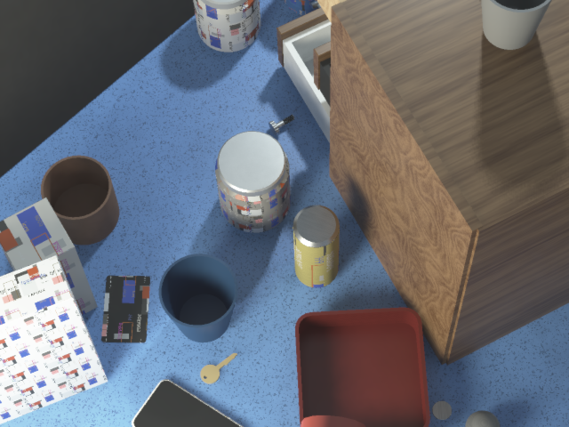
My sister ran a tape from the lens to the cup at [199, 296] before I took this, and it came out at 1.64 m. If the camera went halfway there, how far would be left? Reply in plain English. That would be 0.82 m.
